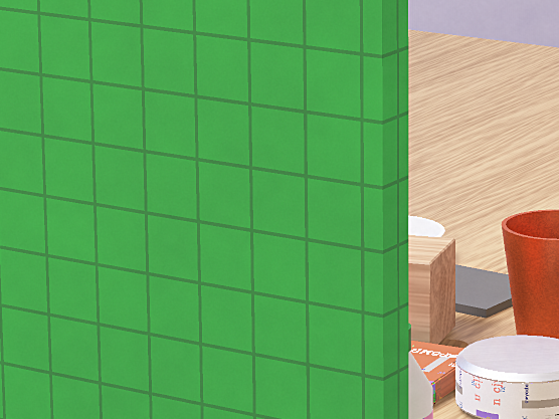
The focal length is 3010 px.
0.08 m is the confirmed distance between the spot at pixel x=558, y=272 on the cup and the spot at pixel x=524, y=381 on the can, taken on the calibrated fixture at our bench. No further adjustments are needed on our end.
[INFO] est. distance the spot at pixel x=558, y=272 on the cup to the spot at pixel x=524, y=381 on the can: 0.08 m.
